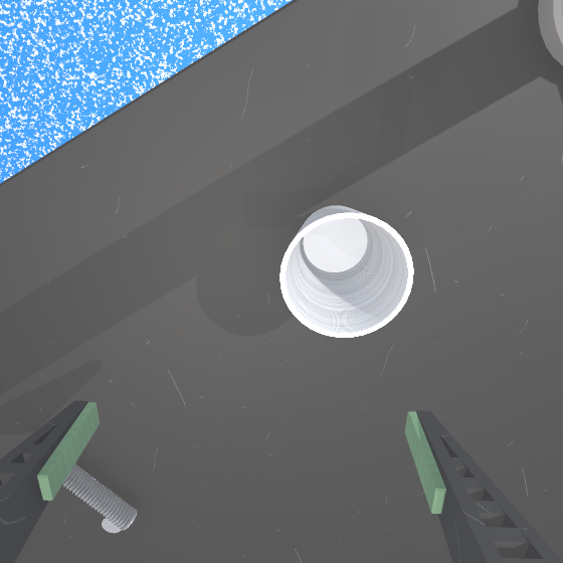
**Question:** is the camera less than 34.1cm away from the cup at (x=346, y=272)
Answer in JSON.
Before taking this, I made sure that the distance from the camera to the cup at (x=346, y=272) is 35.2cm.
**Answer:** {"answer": false}

